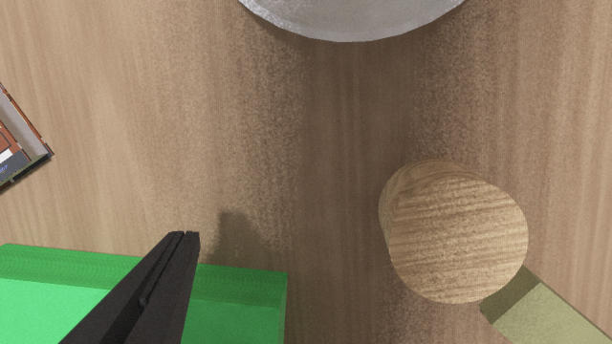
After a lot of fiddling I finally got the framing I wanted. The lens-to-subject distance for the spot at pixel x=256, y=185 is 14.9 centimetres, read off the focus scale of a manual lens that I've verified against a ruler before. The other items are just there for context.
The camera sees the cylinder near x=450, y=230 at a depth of 11.5 centimetres.
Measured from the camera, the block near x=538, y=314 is 13.9 centimetres away.
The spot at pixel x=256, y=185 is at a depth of 14.9 centimetres.
